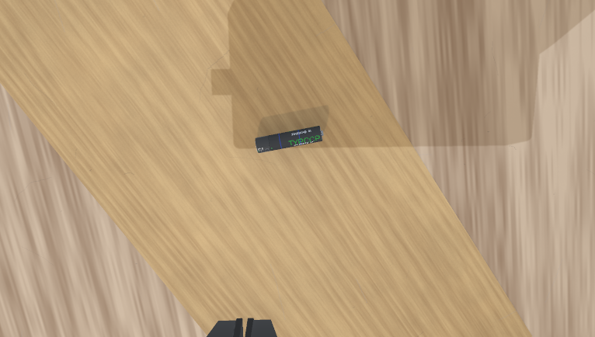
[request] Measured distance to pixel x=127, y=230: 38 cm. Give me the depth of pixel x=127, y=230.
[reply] I'll go with the given 38 cm.
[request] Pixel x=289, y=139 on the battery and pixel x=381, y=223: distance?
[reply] 9.3 cm
